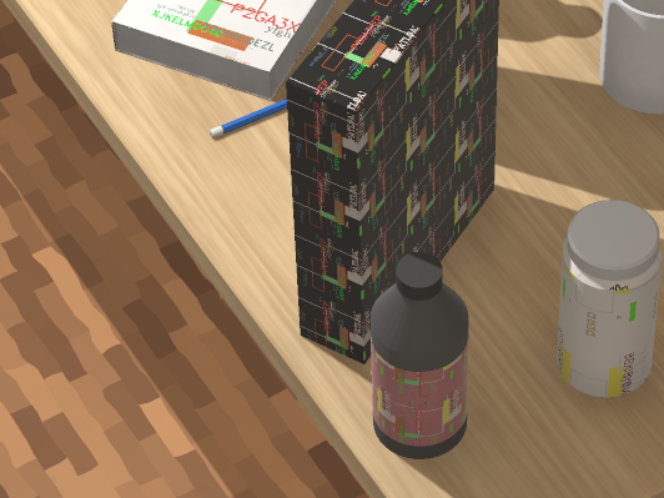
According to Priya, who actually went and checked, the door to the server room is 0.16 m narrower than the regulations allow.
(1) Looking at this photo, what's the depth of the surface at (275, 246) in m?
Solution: approx. 2.04 m
